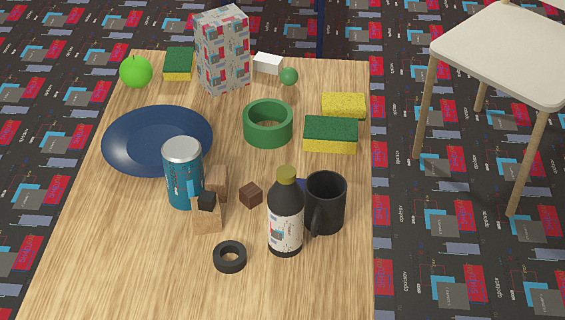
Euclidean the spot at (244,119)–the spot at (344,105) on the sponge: 20.5 centimetres
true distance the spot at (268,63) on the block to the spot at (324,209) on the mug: 47.1 centimetres
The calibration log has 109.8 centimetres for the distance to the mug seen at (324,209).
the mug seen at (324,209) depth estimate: 109.8 centimetres
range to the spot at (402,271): 203.8 centimetres
